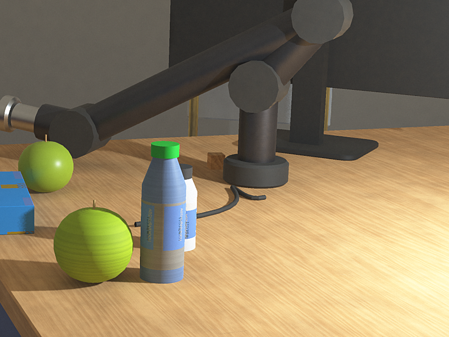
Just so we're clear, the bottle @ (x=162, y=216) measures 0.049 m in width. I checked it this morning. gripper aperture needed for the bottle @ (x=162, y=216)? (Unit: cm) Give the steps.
Physical span = 4.9 cm (from the question)
There's nothing to calculate: the width is 4.9 cm.
